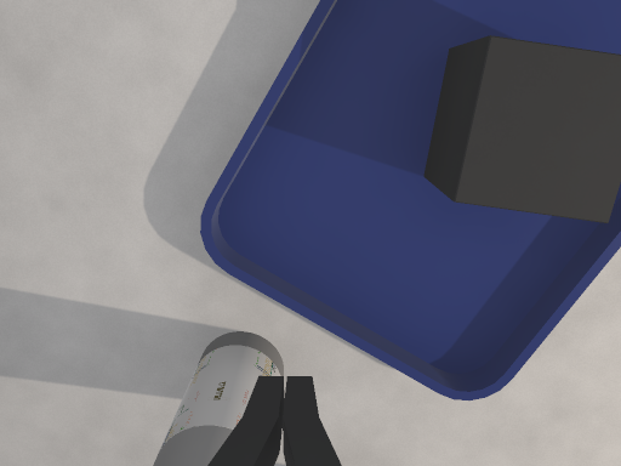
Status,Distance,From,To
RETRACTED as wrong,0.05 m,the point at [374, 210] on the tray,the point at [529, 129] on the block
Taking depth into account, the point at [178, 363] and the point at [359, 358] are 0.1 m apart.
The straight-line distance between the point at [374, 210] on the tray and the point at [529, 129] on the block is 0.08 m.
